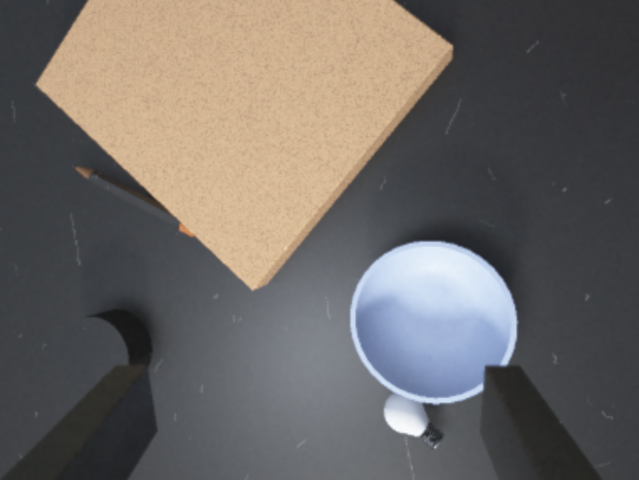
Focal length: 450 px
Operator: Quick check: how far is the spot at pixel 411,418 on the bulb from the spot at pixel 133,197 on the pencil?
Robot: About 23.9 cm
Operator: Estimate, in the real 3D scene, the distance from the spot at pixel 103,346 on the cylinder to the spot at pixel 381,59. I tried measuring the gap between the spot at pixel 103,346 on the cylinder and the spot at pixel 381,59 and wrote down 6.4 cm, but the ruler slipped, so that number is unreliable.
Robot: About 26.5 cm
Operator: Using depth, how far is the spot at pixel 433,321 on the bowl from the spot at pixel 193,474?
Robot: About 21.1 cm
